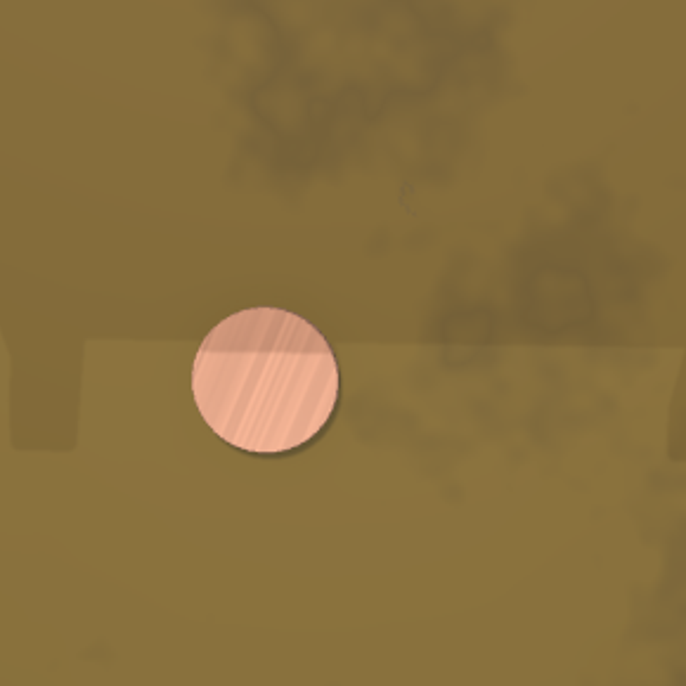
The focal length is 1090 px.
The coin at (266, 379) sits 160 millimeters from the camera.
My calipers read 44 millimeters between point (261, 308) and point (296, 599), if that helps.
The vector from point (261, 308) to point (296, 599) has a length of 44 millimeters.
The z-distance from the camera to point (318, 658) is 167 millimeters.
